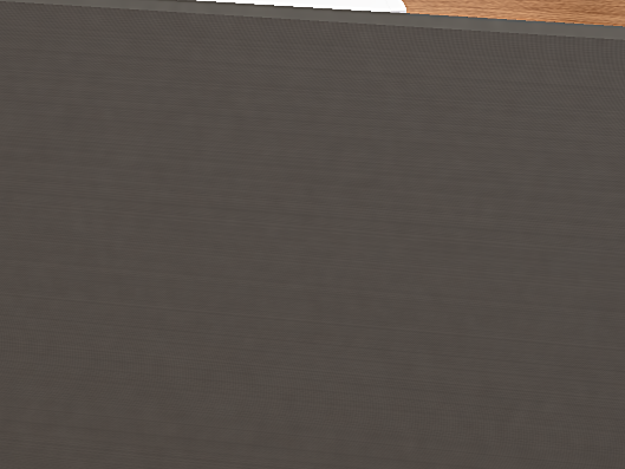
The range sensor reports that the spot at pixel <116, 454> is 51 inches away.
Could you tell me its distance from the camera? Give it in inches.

51 inches.

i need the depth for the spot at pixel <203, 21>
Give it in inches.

~39.9 inches.

